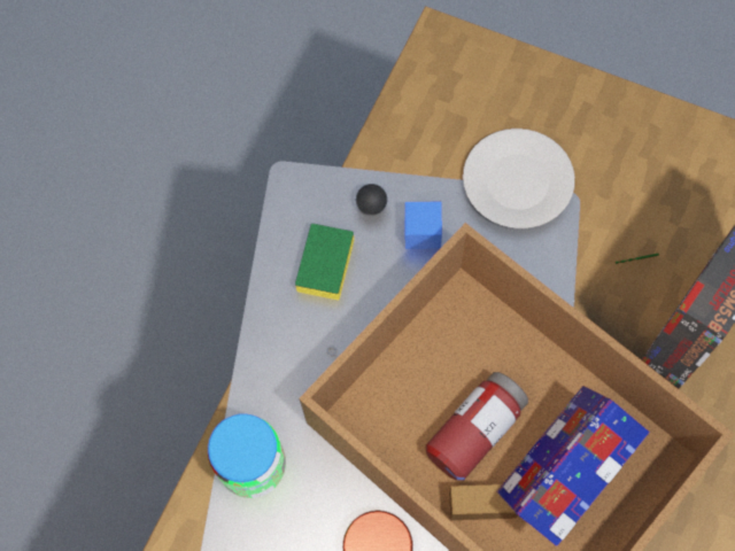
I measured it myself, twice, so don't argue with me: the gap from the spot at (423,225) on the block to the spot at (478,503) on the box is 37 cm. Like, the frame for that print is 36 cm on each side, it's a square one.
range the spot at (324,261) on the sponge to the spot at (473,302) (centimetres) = 21
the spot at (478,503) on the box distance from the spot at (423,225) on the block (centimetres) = 37
